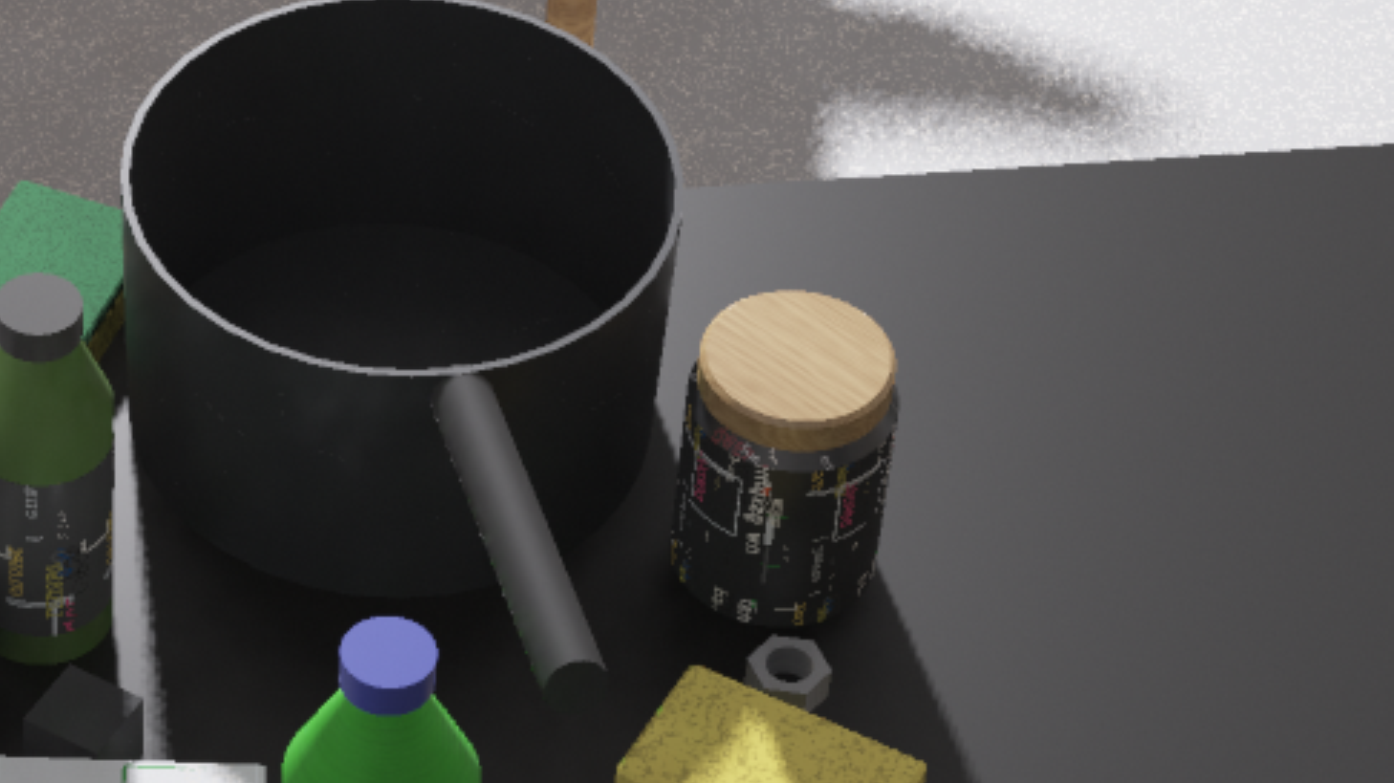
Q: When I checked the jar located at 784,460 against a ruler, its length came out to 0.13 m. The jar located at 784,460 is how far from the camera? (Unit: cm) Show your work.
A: Physical size ≈ 13.0 cm, as given
Opposite edges: (760, 624), (808, 292)
Size in the image = √((808 - 760)² + (624 - 292)²) = 335 px
Focal length ≈ 5530 px
Depth = focal length × physical size / size in the image = 5530 × 13.0 / 335 = 214.6 cm
